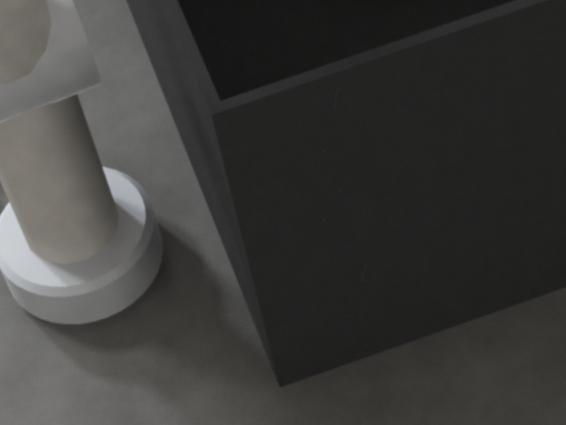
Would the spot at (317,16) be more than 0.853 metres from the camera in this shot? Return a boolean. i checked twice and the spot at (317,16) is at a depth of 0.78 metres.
False
